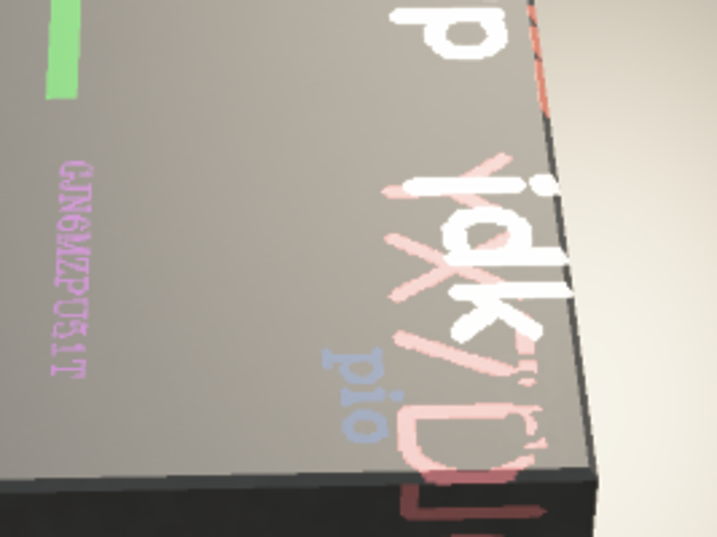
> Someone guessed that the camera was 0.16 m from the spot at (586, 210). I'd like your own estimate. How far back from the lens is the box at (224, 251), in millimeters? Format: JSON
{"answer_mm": 253}
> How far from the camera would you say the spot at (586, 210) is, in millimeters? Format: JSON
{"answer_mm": 362}
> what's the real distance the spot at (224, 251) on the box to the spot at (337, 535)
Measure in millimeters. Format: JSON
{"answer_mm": 29}
